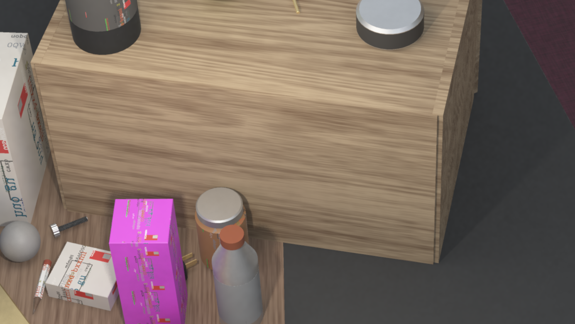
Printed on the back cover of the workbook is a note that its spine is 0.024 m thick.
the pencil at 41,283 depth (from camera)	2.14 m
